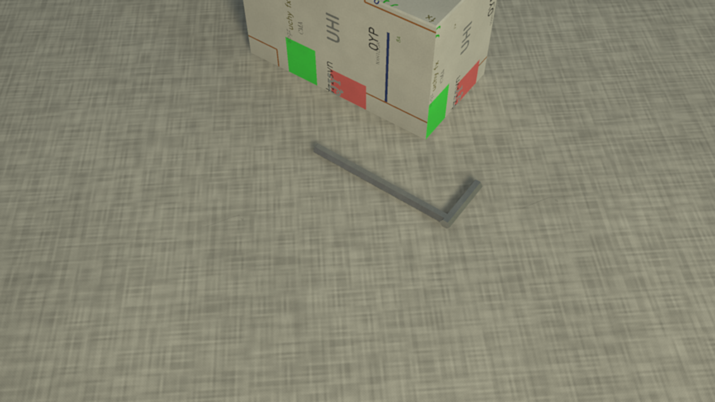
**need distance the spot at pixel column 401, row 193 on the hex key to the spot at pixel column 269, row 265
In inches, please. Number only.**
3

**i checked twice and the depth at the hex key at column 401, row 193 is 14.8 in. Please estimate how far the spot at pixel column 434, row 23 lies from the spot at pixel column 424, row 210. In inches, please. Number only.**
3.5

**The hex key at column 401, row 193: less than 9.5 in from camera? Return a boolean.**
false

